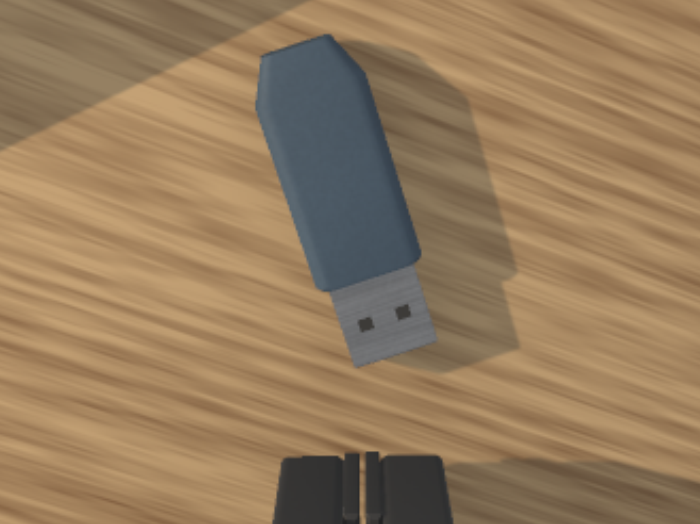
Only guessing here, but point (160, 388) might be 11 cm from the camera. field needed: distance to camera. 15.3 cm.
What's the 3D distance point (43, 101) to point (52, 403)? 4.2 cm.
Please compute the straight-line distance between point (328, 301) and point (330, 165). 2.2 cm.
